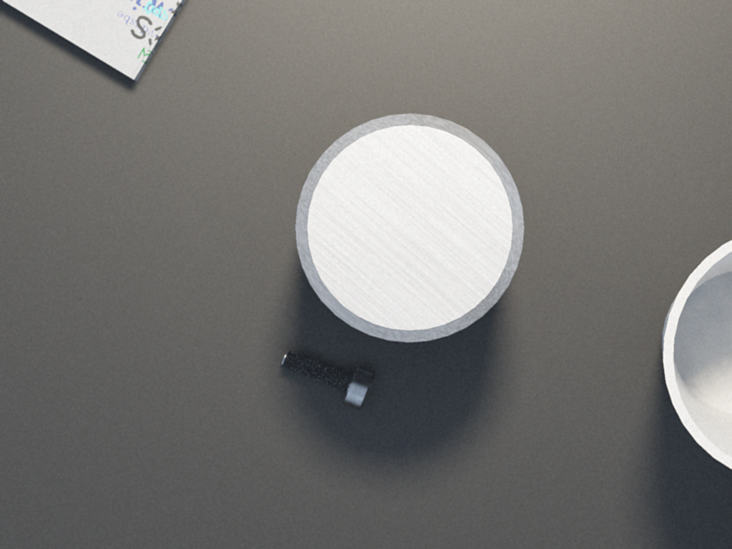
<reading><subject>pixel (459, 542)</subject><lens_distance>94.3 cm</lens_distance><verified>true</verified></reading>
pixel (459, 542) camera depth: 94.3 cm
